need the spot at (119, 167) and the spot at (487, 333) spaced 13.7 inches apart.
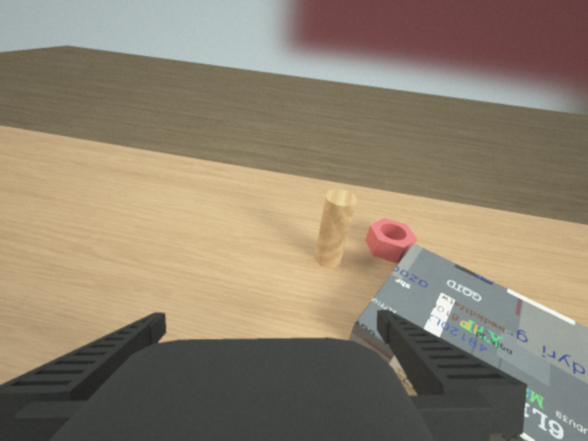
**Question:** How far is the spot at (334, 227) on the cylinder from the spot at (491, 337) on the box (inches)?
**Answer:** 4.9 inches

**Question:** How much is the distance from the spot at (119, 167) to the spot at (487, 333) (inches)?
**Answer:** 16.3 inches

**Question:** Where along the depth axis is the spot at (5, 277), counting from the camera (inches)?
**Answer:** 8.4 inches

